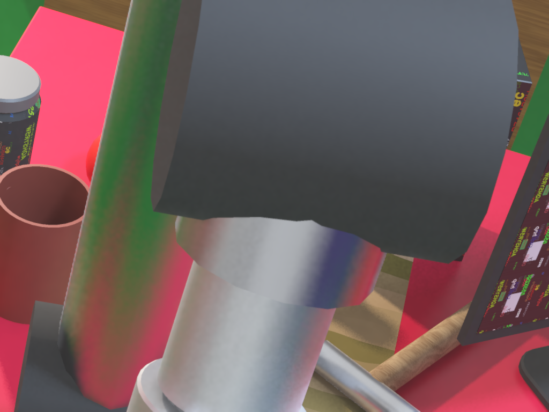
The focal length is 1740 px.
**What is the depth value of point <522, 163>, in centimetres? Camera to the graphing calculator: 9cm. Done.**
Estimated at 176.8cm.

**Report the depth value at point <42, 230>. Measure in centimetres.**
Roughly 135.7cm from the viewpoint.

